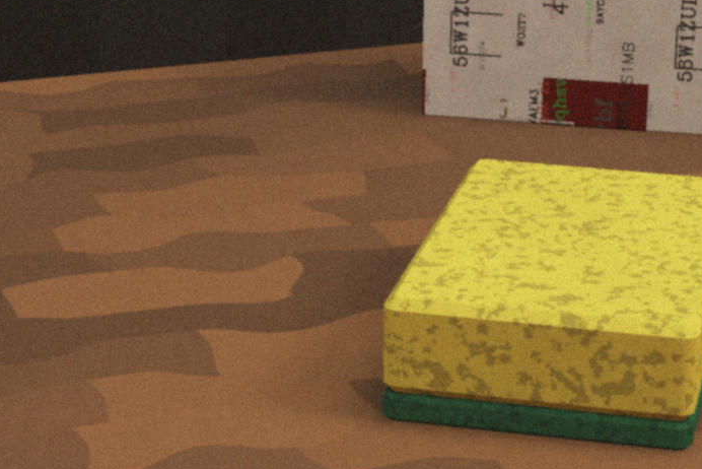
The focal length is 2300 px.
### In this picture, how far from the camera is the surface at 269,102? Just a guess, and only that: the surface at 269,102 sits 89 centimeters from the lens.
67.7 centimeters

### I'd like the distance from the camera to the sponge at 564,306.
45.4 centimeters

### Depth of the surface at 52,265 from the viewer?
54.8 centimeters

